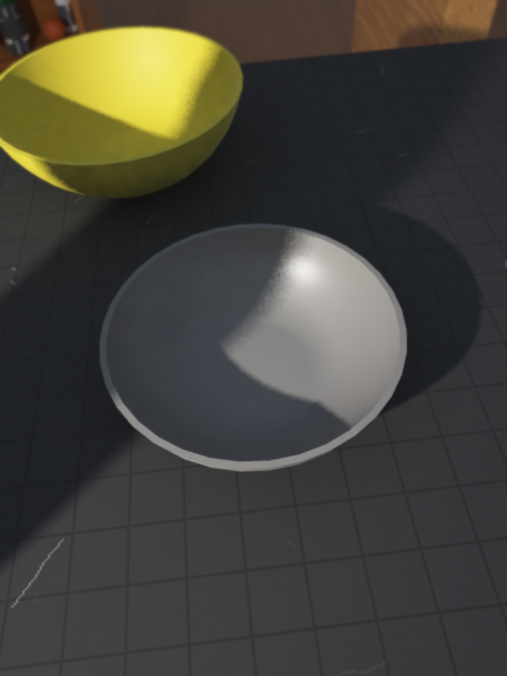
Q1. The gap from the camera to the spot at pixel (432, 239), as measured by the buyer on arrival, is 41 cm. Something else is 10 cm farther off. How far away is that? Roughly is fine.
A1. 51 cm.

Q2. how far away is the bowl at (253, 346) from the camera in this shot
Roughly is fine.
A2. About 35 cm.

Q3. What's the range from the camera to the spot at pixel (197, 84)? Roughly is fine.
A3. About 49 cm.

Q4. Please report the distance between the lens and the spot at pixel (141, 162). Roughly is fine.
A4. About 38 cm.

